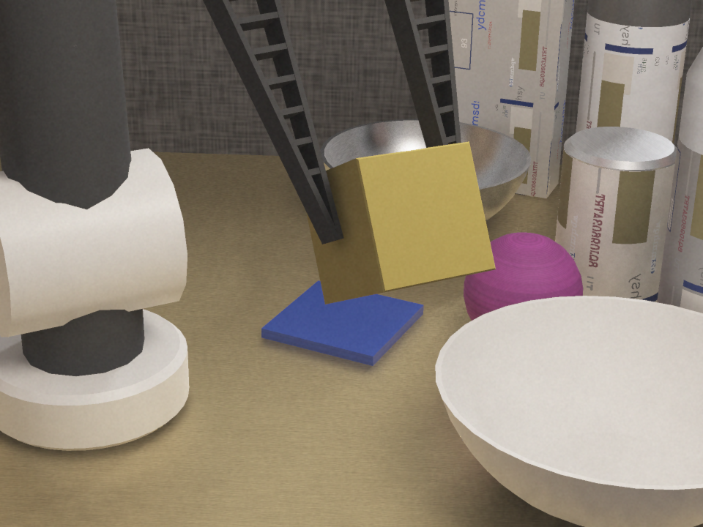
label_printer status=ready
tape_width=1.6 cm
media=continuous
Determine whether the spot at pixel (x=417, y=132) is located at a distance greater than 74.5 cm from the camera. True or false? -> true
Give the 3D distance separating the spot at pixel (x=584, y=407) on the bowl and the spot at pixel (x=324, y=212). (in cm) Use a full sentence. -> The straight-line distance between the spot at pixel (x=584, y=407) on the bowl and the spot at pixel (x=324, y=212) is 41.3 cm.
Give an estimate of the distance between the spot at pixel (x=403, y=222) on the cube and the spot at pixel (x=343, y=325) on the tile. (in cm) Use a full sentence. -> Between the spot at pixel (x=403, y=222) on the cube and the spot at pixel (x=343, y=325) on the tile, the distance is 47.7 cm.
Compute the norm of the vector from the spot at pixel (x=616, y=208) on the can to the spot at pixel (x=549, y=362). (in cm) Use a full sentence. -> A straight line from the spot at pixel (x=616, y=208) on the can to the spot at pixel (x=549, y=362) would be 13.2 cm long.
